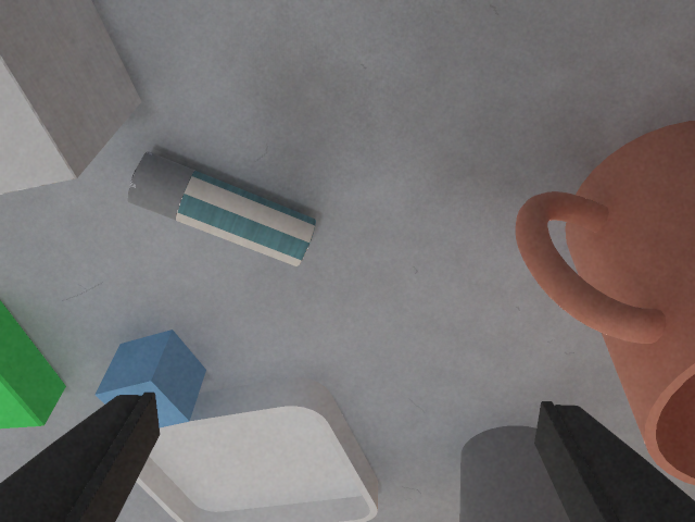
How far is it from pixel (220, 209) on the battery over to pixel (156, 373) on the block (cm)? 9.8 cm.
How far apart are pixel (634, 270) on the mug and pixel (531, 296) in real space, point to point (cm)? 8.4 cm.
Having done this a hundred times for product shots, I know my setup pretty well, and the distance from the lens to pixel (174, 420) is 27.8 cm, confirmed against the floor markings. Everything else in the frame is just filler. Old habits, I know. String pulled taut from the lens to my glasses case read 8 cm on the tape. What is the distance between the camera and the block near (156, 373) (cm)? 26.5 cm.
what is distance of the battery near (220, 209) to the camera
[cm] 21.3 cm.
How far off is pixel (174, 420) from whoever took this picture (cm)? 27.8 cm.
